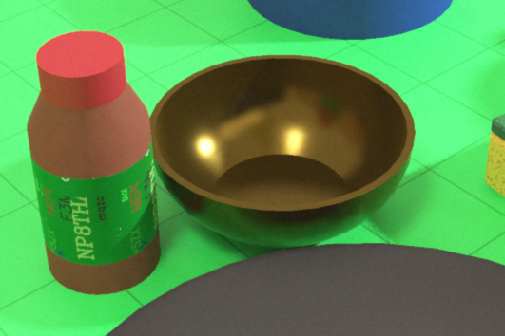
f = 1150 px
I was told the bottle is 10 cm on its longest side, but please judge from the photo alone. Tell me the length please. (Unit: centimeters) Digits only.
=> 9.9
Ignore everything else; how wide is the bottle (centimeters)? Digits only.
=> 4.2
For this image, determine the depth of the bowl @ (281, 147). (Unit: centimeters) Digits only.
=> 48.8
